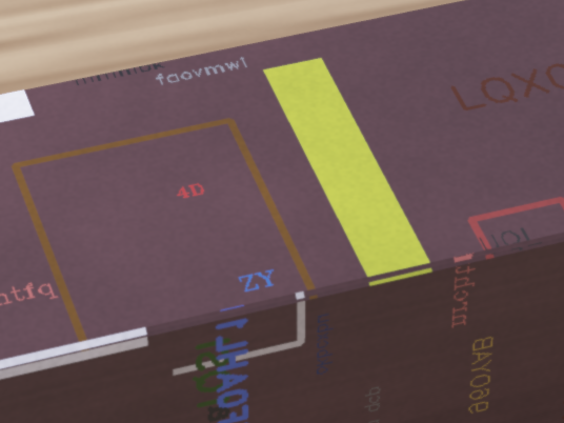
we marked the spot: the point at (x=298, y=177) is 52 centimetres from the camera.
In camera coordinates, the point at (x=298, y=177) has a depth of 52 centimetres.
